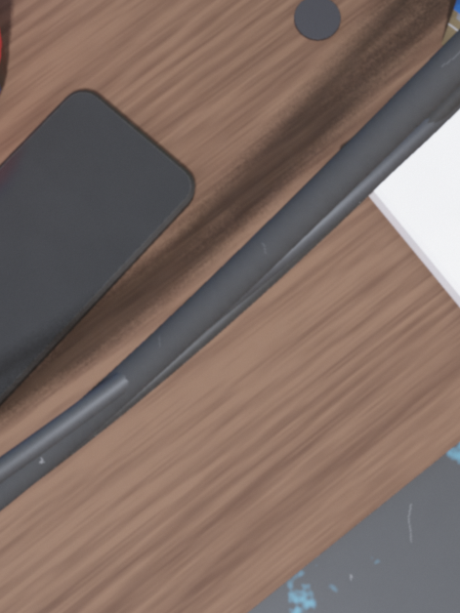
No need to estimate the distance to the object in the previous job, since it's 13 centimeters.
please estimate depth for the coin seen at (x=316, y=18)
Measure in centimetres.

75.6 cm.

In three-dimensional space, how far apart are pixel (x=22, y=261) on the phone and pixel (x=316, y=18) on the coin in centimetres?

16.7 cm.

